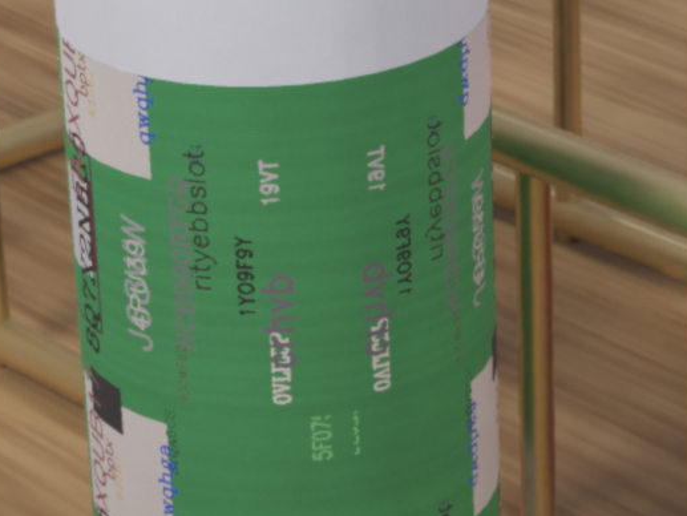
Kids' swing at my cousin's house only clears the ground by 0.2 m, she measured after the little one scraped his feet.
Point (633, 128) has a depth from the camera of 0.97 m.
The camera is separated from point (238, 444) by 0.64 m.
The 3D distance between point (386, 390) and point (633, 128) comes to 0.35 m.
